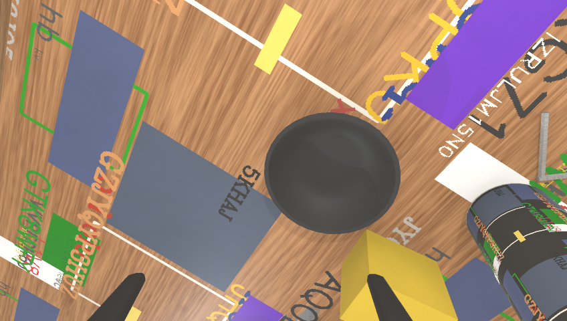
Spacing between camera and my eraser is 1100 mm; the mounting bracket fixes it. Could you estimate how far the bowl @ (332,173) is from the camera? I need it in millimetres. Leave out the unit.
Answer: 228
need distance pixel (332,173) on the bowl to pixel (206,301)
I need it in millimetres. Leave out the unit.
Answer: 197
